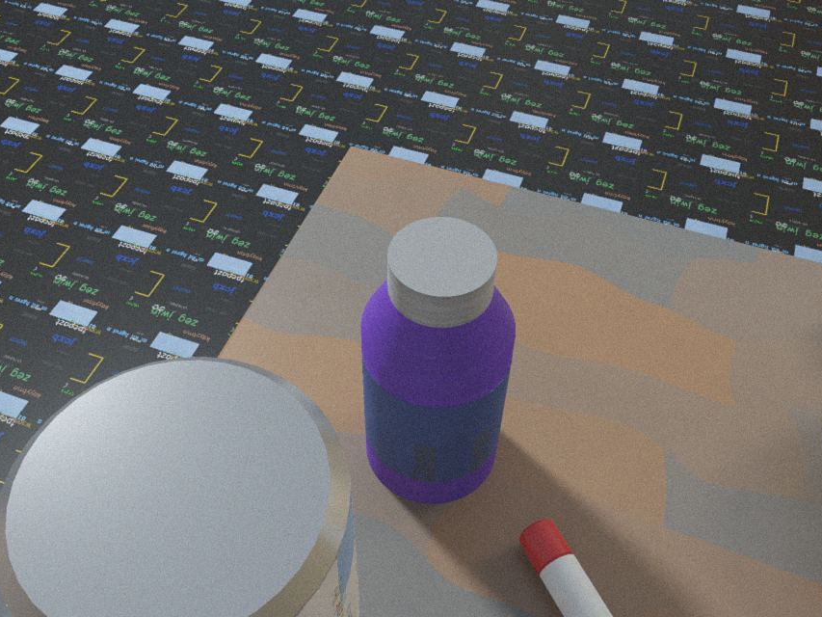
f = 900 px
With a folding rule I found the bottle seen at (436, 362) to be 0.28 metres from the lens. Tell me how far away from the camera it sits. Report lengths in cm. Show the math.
Distance: about 28.0 cm (as stated)
There's nothing to calculate: the depth is 28.0 cm.
